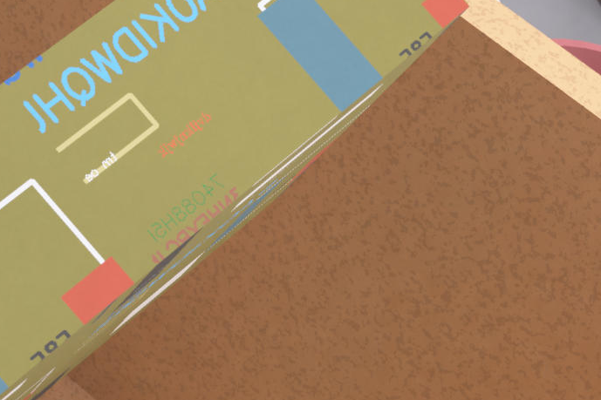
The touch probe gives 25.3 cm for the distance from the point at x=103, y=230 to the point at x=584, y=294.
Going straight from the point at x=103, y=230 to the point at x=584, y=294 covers 25.3 cm.
